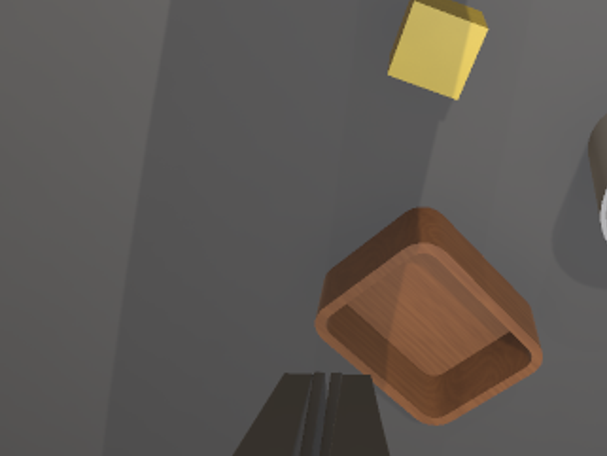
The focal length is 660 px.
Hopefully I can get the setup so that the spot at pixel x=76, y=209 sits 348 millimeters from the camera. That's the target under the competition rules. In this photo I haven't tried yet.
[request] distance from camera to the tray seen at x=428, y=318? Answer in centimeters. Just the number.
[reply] 48.4
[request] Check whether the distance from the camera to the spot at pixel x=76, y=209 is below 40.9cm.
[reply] No
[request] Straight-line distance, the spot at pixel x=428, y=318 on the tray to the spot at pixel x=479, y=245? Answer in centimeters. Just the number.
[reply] 7.2
